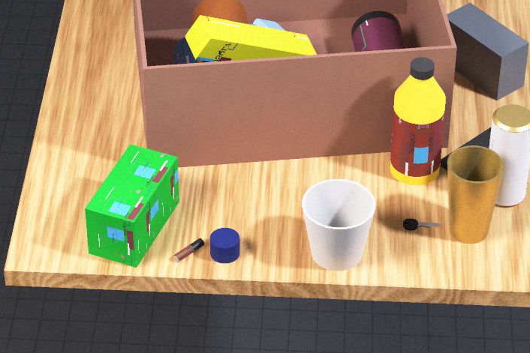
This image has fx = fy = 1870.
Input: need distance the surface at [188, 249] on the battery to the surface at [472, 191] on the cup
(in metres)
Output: 0.36 metres
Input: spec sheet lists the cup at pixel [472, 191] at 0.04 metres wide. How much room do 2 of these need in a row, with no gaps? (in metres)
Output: 0.08 metres
